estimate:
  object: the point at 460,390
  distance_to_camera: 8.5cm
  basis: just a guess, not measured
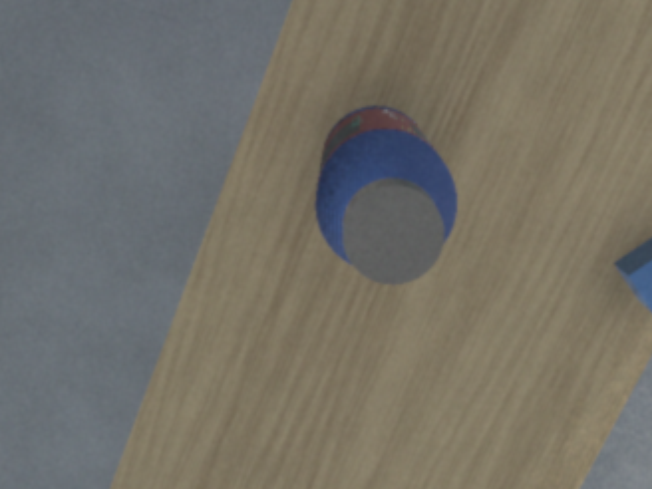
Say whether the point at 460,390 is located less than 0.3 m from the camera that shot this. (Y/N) N
